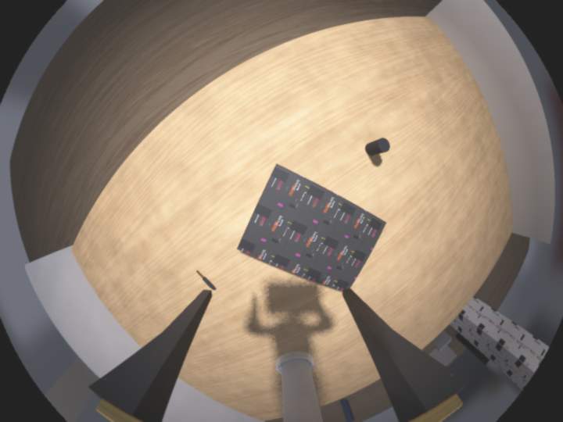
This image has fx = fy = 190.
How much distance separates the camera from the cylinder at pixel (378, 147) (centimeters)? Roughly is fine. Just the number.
24

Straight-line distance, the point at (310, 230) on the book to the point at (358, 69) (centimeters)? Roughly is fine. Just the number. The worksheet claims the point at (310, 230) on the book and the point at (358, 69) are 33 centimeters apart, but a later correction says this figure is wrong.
32

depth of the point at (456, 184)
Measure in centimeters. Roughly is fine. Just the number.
30

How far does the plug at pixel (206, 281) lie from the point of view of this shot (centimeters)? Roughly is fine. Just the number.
30

